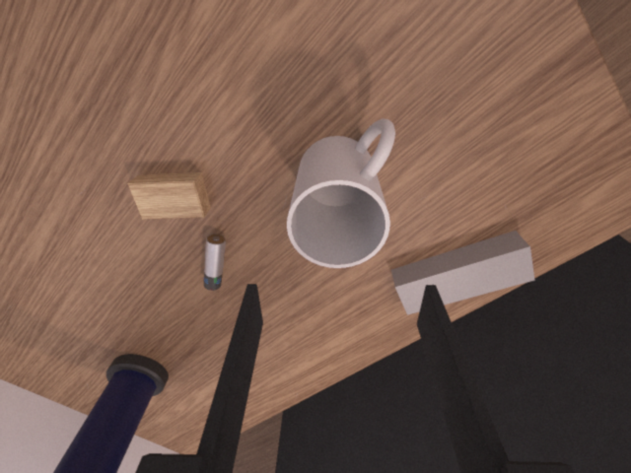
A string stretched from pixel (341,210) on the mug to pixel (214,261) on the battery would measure 15 cm.
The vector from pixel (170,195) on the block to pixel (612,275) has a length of 70 cm.
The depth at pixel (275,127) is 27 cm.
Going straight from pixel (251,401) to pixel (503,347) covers 43 cm.
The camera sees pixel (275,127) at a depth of 27 cm.
